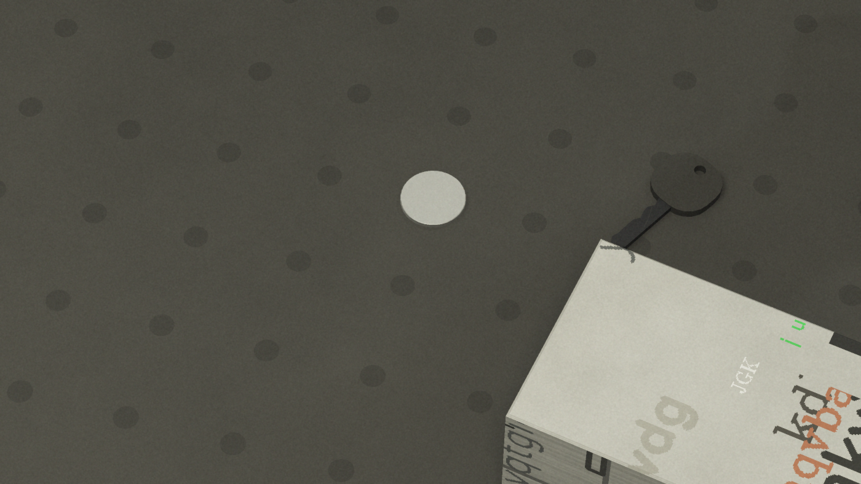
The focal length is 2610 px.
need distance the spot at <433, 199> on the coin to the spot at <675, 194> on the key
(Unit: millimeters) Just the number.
80
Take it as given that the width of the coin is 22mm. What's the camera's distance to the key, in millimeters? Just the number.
880
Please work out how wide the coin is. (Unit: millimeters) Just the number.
22
